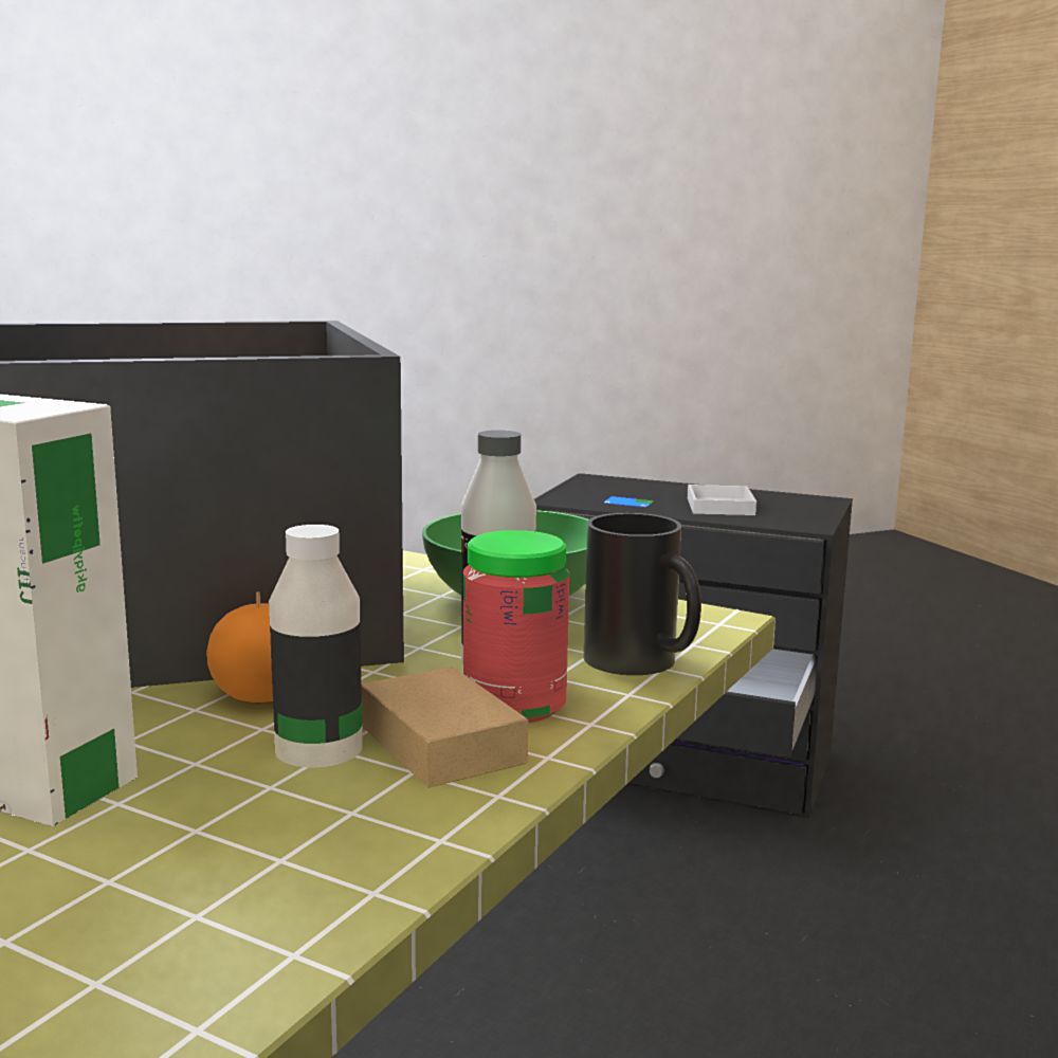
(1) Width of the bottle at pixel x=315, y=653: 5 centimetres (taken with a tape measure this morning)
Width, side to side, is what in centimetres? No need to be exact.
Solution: 5 centimetres
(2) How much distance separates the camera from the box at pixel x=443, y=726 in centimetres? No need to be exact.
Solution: 67 centimetres
